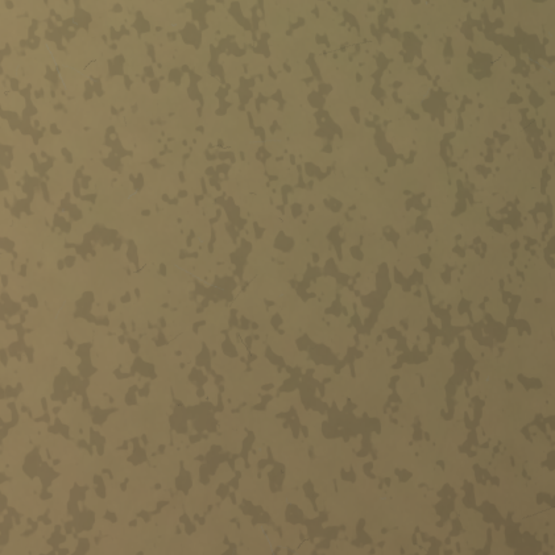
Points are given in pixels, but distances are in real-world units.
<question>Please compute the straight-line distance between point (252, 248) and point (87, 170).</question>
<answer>2.6 cm</answer>
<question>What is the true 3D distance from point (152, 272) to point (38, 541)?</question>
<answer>3.7 cm</answer>
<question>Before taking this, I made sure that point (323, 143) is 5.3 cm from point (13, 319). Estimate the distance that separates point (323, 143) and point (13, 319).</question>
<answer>5.3 cm</answer>
